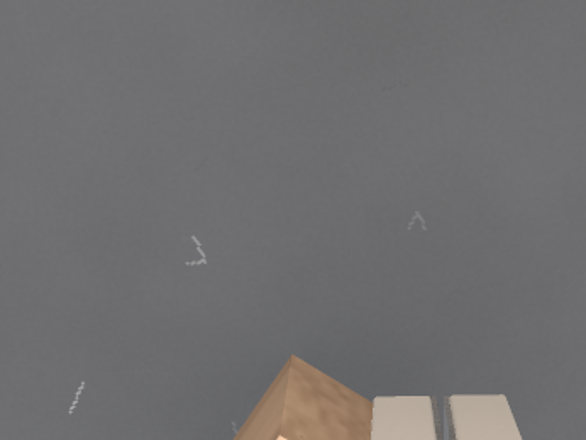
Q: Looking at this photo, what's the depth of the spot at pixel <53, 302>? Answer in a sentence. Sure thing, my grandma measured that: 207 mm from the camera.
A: The camera sees the spot at pixel <53, 302> at a depth of 207 mm.
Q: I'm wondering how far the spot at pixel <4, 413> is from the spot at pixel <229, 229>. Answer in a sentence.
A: From the spot at pixel <229, 229> to the spot at pixel <4, 413> it is 60 mm.
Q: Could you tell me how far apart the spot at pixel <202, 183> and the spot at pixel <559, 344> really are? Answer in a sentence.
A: Measured in 3D, the distance from the spot at pixel <202, 183> to the spot at pixel <559, 344> is 76 mm.
